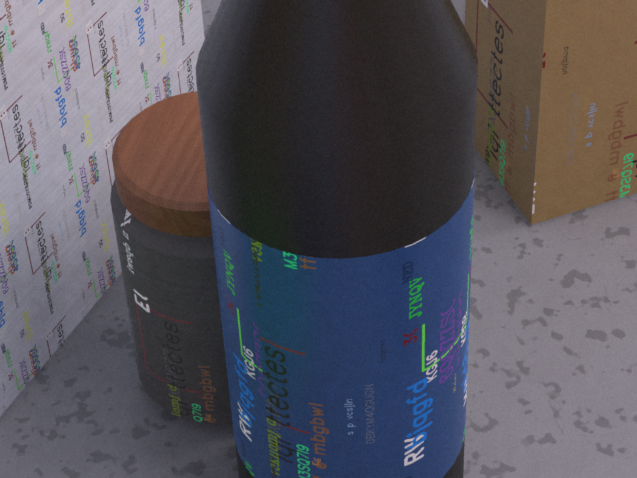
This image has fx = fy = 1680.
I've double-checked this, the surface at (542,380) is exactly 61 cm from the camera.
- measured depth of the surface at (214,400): 58 cm
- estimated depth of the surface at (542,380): 61 cm
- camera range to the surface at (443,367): 49 cm
